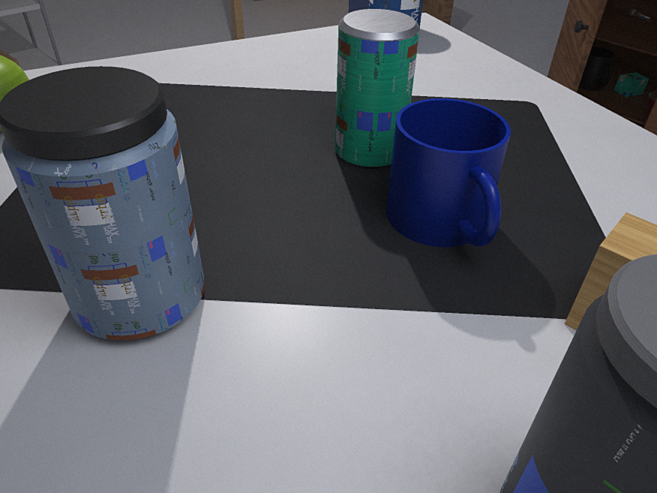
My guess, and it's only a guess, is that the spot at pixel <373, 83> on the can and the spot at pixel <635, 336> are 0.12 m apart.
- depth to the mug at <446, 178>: 0.37 m
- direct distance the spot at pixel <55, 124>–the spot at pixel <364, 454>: 0.221 m
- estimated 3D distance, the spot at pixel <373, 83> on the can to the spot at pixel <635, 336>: 0.327 m
